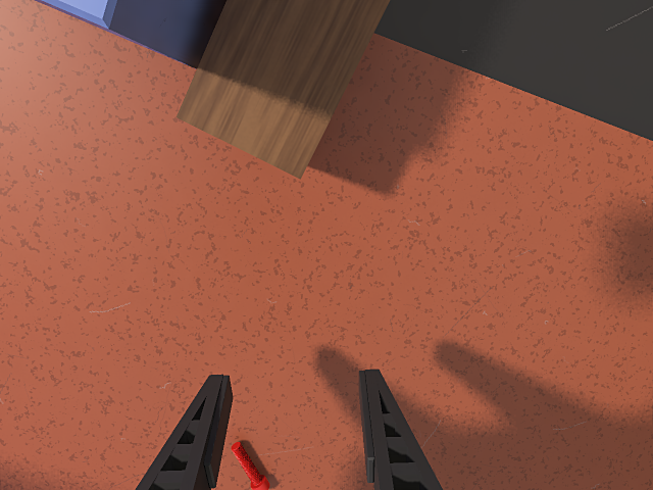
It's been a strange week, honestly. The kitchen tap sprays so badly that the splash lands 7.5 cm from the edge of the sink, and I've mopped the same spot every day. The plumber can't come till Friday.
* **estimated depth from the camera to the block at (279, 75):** 11.3 cm
